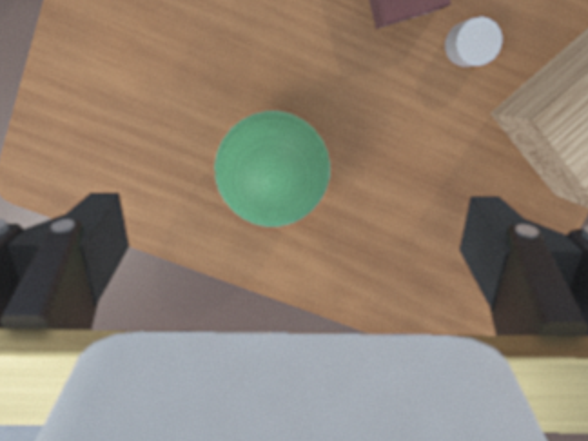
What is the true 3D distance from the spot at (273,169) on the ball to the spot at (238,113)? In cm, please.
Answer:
6.3
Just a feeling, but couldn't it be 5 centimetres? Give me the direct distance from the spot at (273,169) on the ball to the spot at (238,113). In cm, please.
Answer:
6.3
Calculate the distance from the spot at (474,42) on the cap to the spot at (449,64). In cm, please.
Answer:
2
